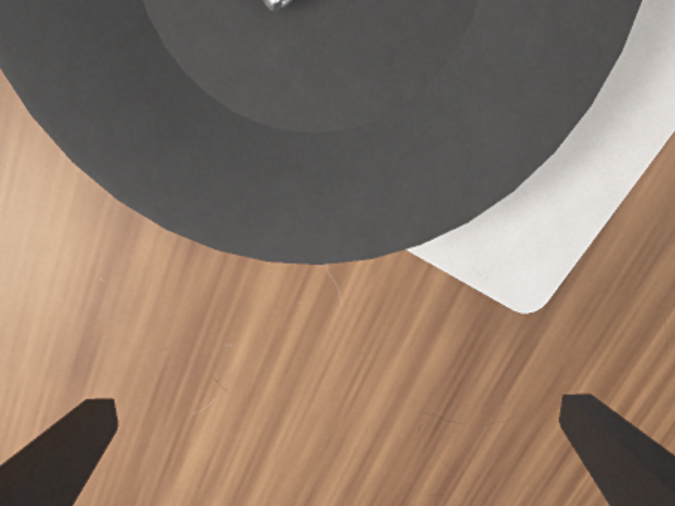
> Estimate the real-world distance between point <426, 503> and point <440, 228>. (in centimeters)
13.1cm
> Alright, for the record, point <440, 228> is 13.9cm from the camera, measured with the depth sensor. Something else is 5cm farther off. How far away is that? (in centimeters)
18.9cm
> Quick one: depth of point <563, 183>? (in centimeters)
15.8cm
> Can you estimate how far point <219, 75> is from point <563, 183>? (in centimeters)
12.2cm
